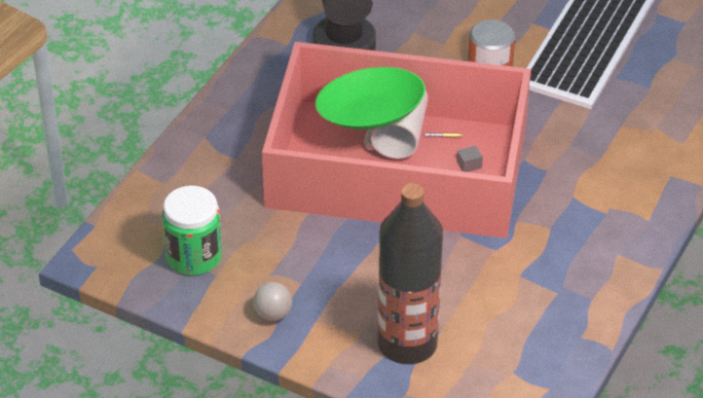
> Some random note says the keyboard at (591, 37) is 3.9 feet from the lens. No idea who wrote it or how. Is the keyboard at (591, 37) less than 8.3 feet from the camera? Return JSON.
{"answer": false}
